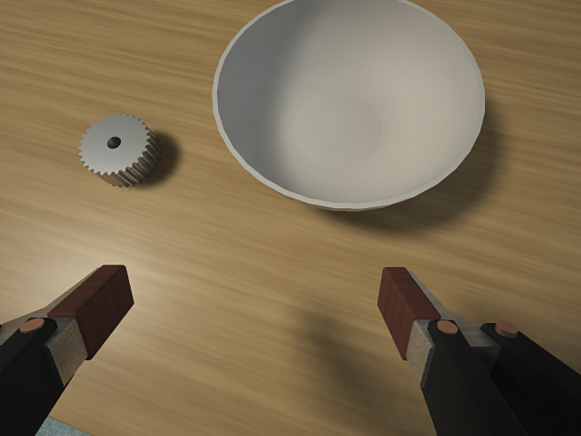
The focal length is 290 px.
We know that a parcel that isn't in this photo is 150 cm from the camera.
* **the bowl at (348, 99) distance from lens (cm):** 22.5
